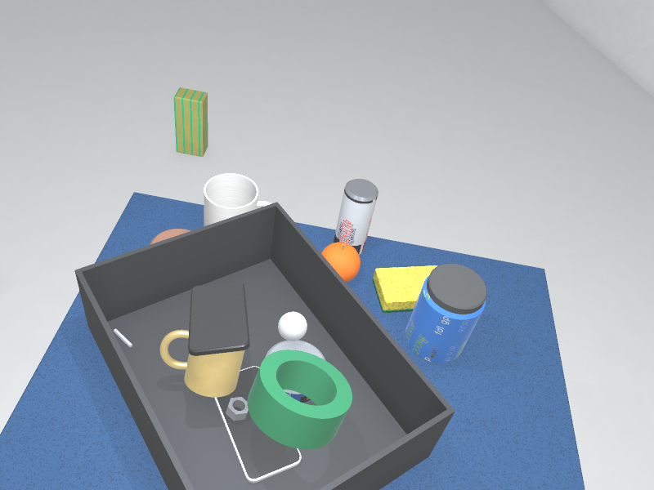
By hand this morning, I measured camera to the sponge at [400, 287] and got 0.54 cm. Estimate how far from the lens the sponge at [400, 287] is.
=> I think there's been a mix-up: it looks like 94.2 cm, not 0.54 cm.
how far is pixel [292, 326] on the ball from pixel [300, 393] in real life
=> 9 cm
